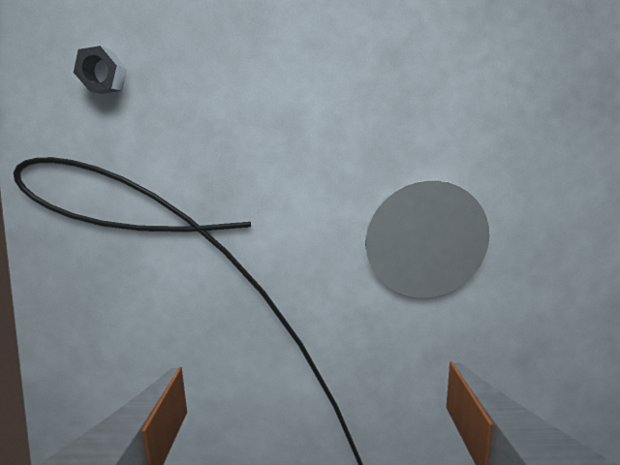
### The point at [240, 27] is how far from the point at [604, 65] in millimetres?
241

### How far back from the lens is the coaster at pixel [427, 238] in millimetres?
268

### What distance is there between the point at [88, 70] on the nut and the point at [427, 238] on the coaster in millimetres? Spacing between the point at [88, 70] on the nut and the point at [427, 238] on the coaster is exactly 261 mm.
261

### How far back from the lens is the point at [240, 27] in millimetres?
237

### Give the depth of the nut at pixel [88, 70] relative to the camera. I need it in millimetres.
239

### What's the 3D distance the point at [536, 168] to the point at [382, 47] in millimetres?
137

